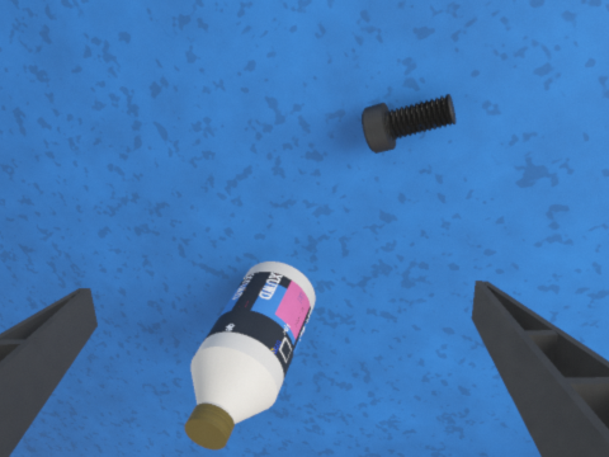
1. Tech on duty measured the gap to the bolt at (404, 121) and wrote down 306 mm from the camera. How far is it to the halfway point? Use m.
0.153
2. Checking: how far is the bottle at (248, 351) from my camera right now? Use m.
0.34
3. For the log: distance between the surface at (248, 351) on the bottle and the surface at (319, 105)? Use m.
0.177
